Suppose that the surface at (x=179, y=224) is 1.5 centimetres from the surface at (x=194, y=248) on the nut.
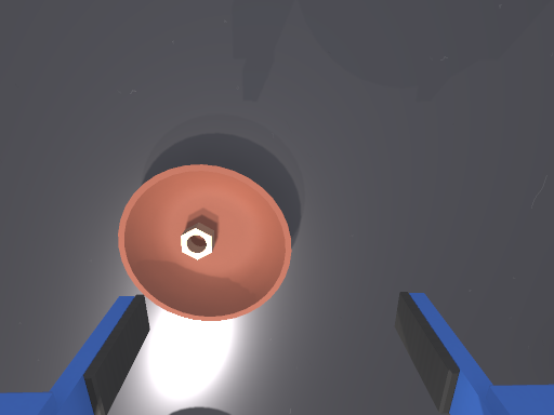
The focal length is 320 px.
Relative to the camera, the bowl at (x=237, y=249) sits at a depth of 17.6 centimetres.
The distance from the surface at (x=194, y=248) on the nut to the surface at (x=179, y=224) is 1.5 centimetres.
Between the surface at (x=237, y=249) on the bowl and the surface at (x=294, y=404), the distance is 12.3 centimetres.
